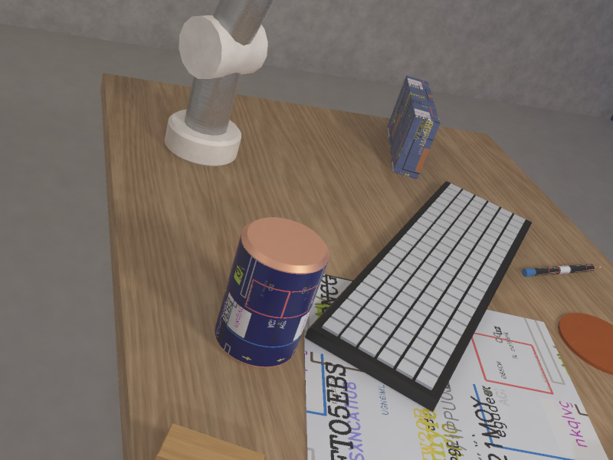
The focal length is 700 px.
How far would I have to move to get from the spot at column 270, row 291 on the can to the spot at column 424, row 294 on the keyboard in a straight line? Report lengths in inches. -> 9 inches.
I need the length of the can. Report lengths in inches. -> 5 inches.
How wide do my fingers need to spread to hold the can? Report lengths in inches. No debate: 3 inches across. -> 3 inches.
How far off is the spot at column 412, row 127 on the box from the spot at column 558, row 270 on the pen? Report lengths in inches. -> 11 inches.
